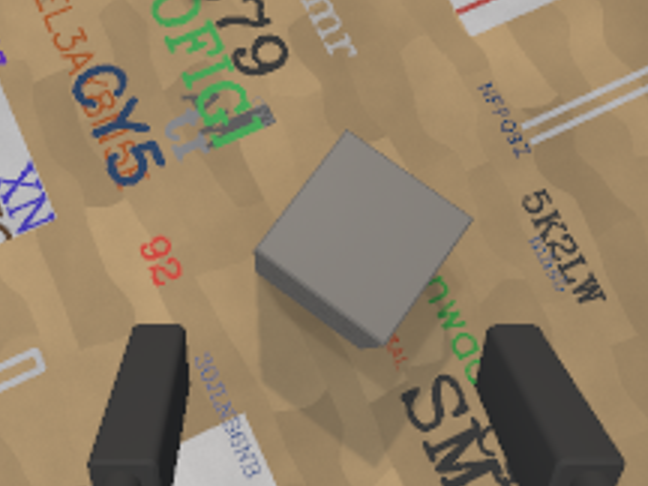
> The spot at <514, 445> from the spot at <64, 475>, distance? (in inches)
7 in.
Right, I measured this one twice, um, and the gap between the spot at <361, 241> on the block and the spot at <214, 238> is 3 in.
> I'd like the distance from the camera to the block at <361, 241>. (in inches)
8 in.
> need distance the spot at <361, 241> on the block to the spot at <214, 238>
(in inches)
3 in.
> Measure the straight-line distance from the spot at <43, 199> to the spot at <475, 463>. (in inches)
8 in.
